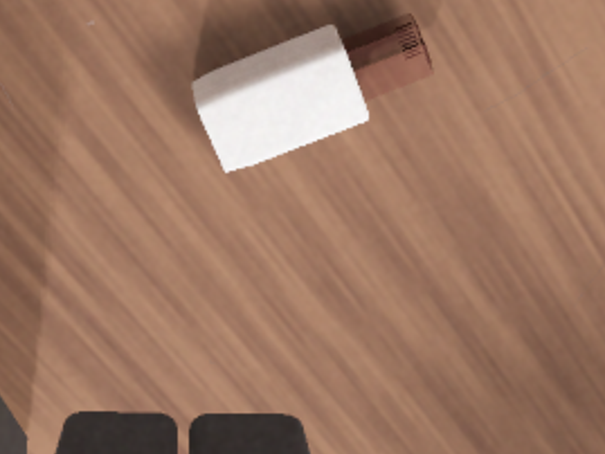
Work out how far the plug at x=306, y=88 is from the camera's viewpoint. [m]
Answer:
0.247 m
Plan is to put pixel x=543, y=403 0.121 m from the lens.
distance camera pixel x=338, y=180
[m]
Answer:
0.274 m
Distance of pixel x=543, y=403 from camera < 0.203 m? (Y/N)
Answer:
N
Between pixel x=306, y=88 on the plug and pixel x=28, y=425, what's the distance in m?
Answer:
0.113 m
